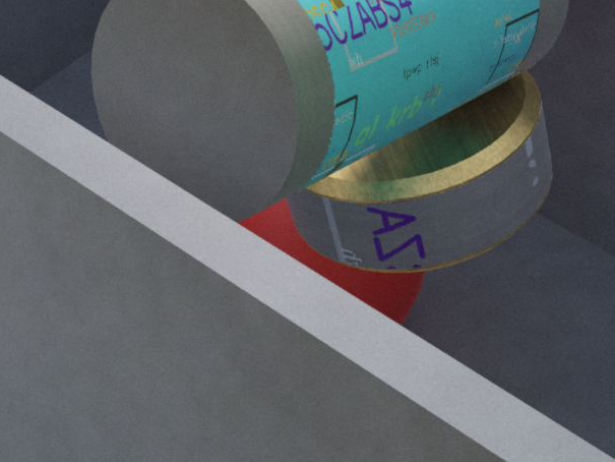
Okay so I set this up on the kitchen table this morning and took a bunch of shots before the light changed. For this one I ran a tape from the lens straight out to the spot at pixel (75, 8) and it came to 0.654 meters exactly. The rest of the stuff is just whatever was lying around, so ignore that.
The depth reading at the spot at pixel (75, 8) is 0.654 meters.
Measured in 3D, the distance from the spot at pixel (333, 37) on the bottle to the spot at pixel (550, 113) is 0.241 meters.
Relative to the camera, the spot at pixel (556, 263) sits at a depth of 0.591 meters.
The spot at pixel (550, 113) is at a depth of 0.571 meters.
